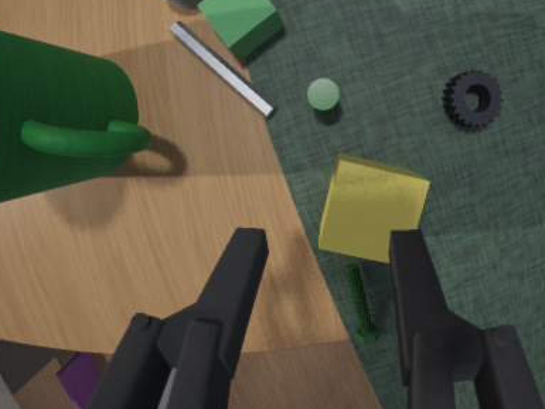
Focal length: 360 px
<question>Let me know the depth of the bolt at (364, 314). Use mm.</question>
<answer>202 millimetres</answer>
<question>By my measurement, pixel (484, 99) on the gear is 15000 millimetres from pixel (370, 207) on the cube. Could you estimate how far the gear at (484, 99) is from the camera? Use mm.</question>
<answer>163 millimetres</answer>
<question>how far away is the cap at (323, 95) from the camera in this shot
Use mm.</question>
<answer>157 millimetres</answer>
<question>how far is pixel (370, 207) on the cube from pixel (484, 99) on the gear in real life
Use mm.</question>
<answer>It looks closer to 92 millimetres, so I'd double-check that 15000 millimetres.</answer>
